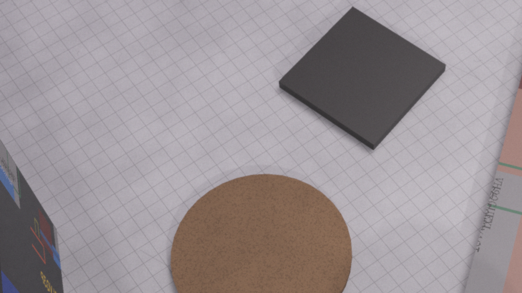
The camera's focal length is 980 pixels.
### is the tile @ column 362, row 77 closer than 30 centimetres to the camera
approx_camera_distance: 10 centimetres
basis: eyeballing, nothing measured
No

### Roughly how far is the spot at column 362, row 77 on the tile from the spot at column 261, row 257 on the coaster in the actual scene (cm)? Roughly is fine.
11

